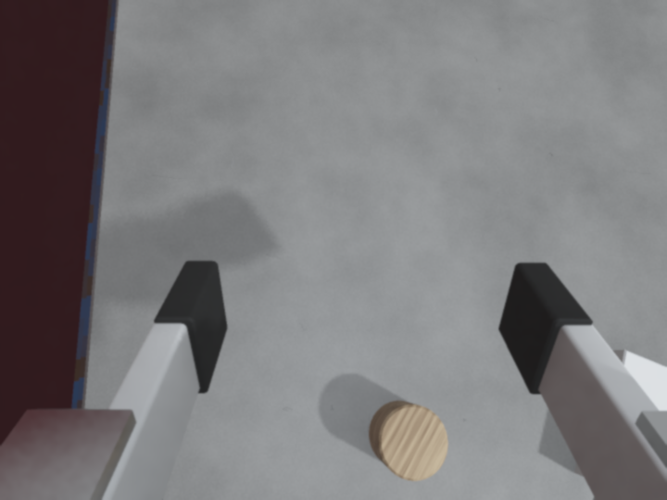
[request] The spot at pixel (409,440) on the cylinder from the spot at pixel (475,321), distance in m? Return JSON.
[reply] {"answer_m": 0.068}
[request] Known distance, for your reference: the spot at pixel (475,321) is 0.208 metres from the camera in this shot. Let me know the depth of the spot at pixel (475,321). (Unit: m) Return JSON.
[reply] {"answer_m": 0.208}
